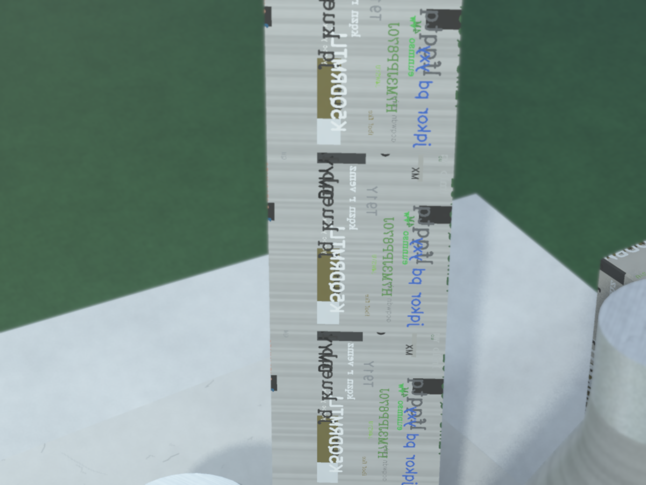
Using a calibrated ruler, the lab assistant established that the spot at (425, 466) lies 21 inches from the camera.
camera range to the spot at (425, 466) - 21 inches
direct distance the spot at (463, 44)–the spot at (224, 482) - 96 inches
